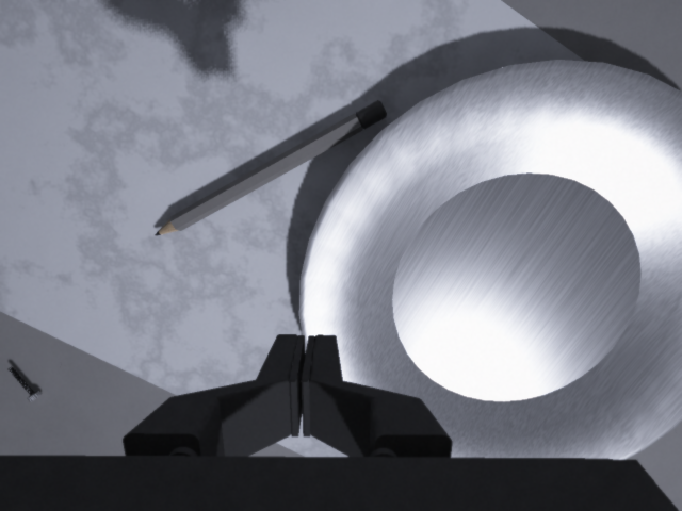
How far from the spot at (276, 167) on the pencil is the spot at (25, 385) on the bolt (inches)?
8.2
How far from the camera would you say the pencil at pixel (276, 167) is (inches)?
8.5
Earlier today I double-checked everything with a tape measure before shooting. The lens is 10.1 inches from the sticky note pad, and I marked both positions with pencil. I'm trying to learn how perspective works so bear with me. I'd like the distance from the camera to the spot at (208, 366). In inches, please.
10.2
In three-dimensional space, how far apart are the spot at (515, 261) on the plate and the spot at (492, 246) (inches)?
0.6
